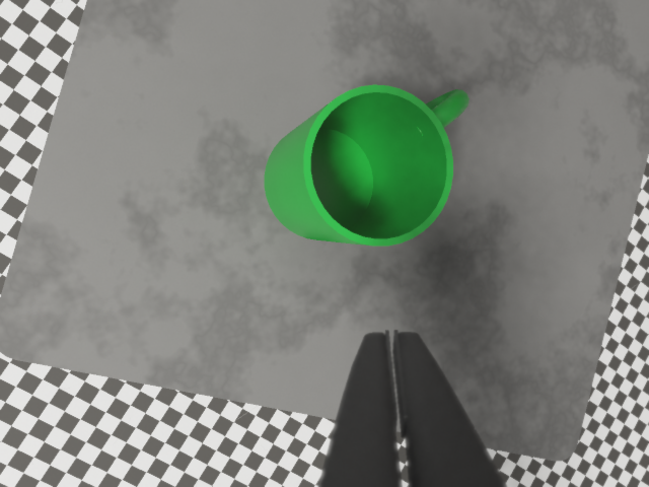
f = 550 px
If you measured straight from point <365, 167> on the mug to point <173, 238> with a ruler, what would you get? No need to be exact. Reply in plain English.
It comes to 0.11 m.
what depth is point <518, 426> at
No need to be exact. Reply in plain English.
0.36 m from the camera.
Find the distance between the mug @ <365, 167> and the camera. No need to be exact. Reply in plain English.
The depth is 0.32 m.
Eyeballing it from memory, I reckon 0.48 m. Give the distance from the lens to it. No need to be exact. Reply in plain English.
0.32 m.
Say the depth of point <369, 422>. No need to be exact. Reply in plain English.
It's about 0.09 m away.
